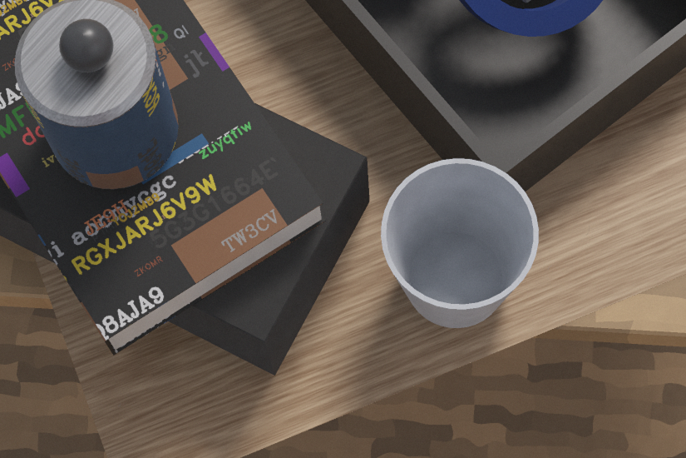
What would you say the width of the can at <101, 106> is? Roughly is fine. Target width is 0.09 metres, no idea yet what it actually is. 0.07 metres.
